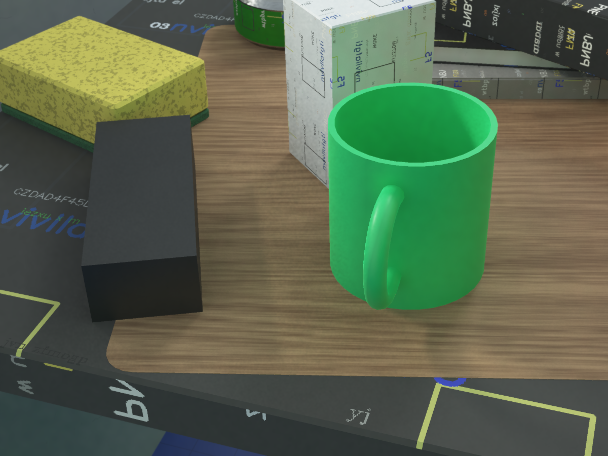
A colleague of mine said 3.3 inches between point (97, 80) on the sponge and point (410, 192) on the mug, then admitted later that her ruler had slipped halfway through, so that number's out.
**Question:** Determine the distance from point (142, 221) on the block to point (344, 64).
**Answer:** Approximately 5 inches

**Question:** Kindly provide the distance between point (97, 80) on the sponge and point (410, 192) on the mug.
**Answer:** Approximately 9.1 inches

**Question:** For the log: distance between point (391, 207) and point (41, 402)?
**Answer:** Approximately 27.2 inches

